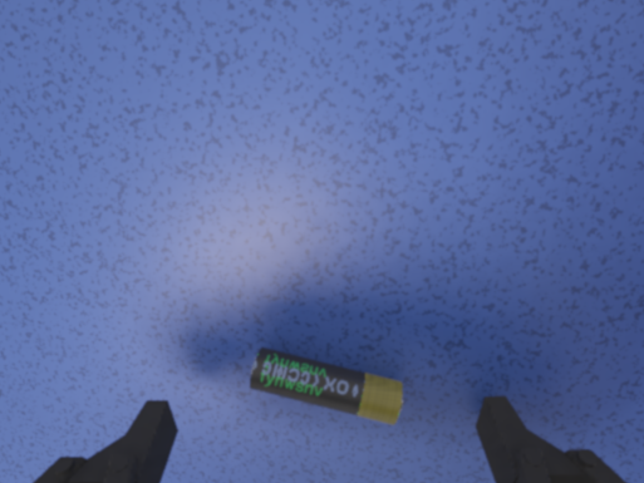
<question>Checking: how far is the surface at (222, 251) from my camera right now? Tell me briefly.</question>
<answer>Roughly 13.3 cm.</answer>
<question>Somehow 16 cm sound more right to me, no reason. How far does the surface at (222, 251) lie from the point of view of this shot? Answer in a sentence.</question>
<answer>Its depth is about 13.3 cm.</answer>
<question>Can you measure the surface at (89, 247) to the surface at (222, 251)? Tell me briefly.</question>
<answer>approx 4.8 cm</answer>
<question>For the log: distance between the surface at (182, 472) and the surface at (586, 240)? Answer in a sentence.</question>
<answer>It comes to 17.9 cm.</answer>
